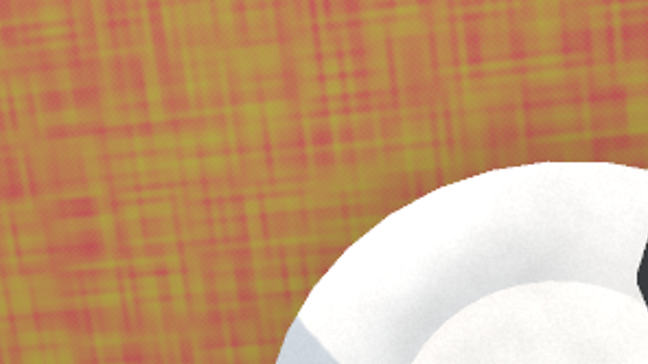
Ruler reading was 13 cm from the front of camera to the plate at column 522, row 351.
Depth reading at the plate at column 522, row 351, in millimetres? 130mm
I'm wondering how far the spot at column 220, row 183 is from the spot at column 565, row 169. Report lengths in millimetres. Approximately 65mm
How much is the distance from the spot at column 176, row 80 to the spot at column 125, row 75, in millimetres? Approximately 10mm
